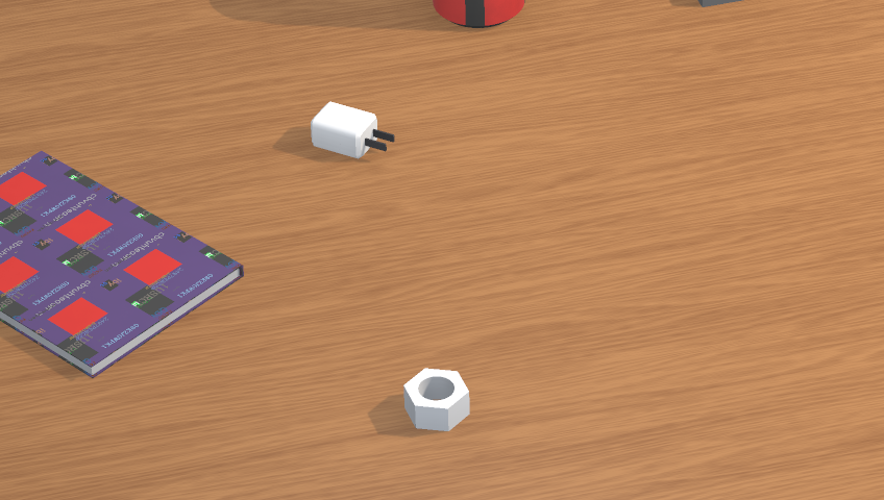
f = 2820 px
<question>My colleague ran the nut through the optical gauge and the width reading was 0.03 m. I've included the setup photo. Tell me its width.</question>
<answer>0.03 m</answer>
